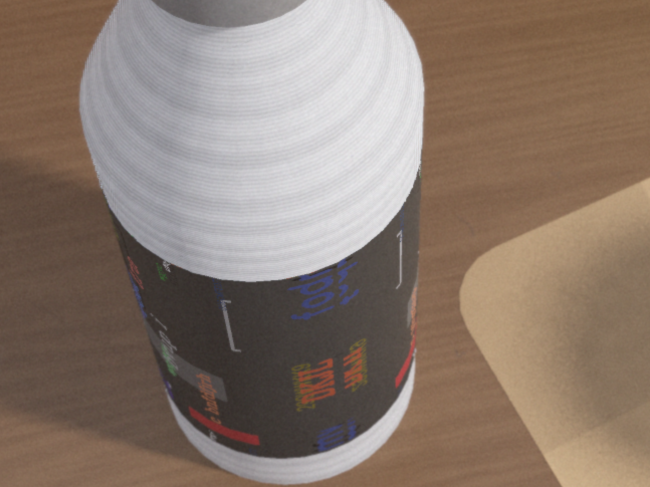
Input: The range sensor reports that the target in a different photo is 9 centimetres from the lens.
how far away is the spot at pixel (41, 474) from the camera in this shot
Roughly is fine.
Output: 33 centimetres.
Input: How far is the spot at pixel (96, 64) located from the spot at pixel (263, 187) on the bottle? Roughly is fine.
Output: 4 centimetres.
